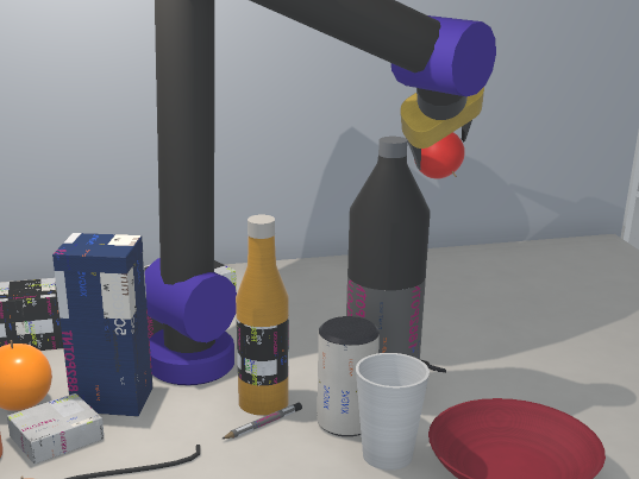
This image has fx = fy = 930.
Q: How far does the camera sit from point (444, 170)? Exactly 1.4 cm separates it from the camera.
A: Roughly 1.43 meters. The 1.4 cm figure must have the wrong number or unit.
